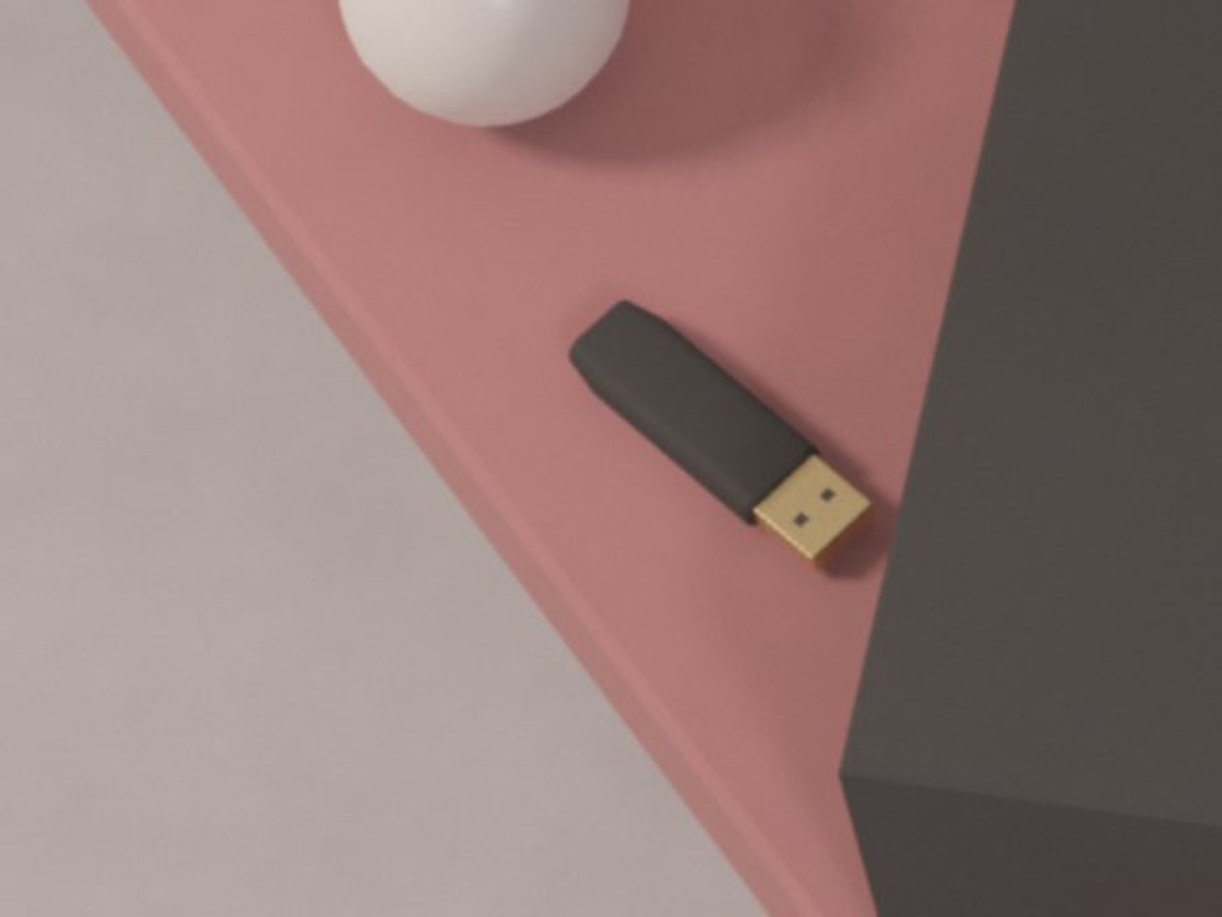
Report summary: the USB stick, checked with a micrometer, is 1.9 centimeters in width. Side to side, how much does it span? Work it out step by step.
Actual size = 1.9 cm (from the question)
There's nothing to calculate: the width is 1.9 cm.
